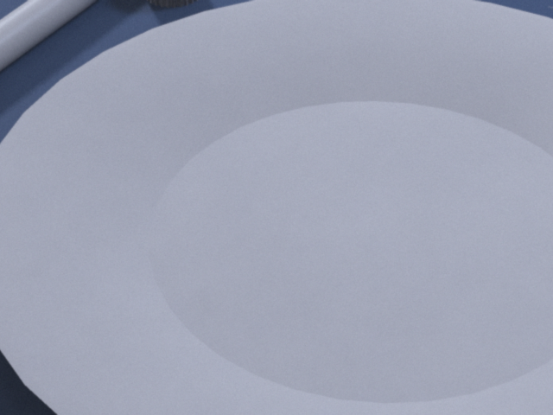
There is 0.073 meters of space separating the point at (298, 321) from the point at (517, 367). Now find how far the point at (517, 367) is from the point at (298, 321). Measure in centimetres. 7.3 centimeters
